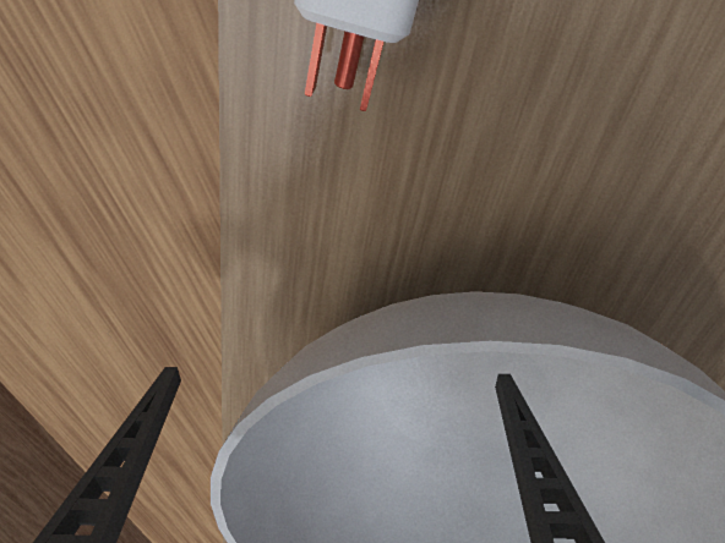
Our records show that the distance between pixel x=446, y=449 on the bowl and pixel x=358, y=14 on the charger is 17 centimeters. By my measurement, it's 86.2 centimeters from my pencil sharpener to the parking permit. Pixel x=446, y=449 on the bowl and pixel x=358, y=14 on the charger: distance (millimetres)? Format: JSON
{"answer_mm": 170}
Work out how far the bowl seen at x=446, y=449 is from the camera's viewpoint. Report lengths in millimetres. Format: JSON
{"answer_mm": 209}
